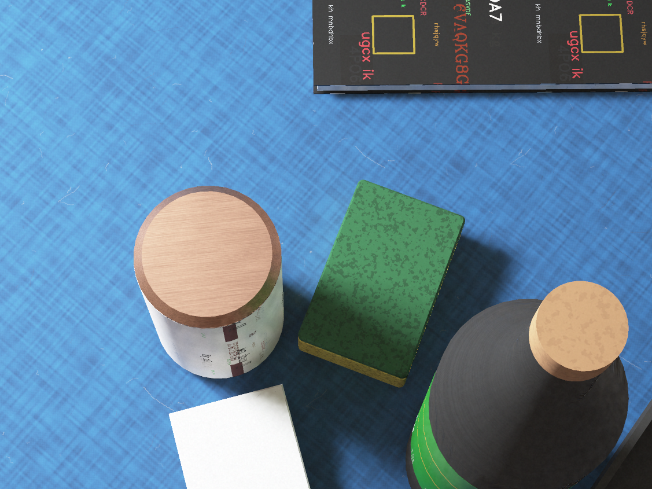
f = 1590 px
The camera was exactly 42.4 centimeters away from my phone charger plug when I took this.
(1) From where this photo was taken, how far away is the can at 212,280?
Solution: 70.1 centimeters
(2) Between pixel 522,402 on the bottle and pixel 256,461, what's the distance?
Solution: 23.3 centimeters
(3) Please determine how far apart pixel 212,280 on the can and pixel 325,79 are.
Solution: 18.5 centimeters
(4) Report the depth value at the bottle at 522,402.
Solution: 57.4 centimeters
